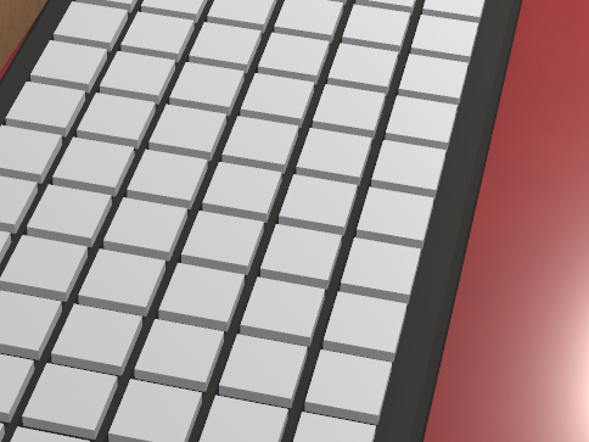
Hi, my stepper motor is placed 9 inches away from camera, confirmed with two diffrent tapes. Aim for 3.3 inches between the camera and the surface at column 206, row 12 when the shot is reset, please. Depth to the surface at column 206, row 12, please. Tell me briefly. Approximately 18.7 inches.
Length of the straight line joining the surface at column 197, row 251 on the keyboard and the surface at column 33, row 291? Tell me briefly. 1.5 inches
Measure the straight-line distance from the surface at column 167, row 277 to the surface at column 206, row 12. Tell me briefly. About 4.2 inches, straight-line.
